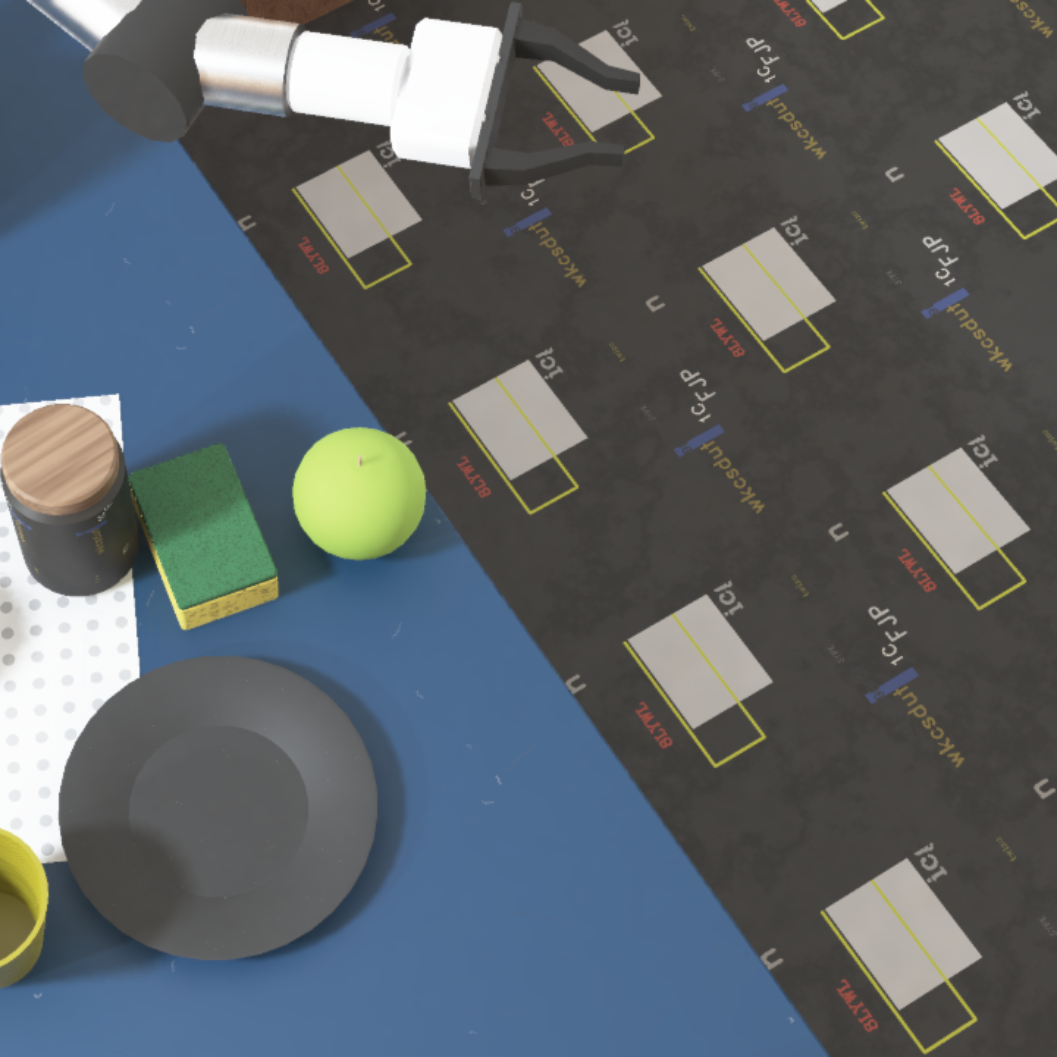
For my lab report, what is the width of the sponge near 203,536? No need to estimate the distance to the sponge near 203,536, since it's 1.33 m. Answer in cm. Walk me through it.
Distance from the camera ≈ 133.0 cm (your figure)
Edges: (153, 555), (253, 516)
Apparent size = √((253 - 153)² + (555 - 516)²) = 107 px
Focal length ≈ 2160 px
Actual size = distance from the camera × apparent size / focal length = 133.0 × 107 / 2160 = 6.6 cm
